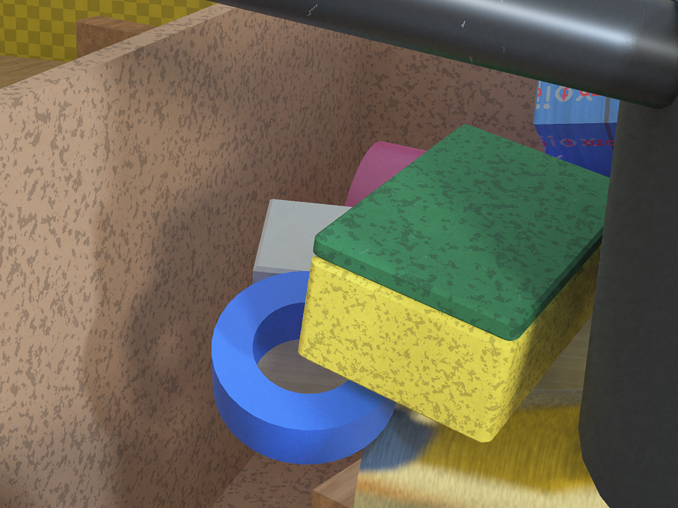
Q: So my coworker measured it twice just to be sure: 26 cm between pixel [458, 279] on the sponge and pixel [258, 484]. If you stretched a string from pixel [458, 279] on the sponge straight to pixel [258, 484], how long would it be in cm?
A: 26cm
